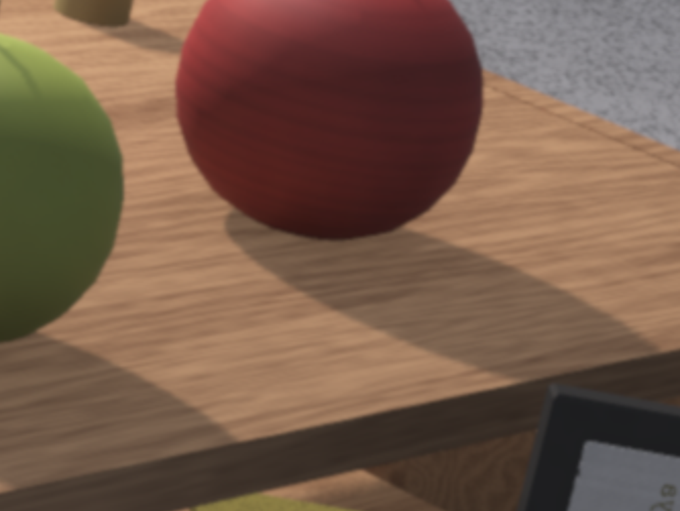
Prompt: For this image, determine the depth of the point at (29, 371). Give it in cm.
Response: 95 cm

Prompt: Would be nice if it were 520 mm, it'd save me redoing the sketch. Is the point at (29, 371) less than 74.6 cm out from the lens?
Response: no

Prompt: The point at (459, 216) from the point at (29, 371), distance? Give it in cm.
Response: 22.3 cm

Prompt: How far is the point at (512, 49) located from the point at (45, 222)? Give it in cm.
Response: 216.5 cm

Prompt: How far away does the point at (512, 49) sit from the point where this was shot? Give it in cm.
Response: 307.3 cm

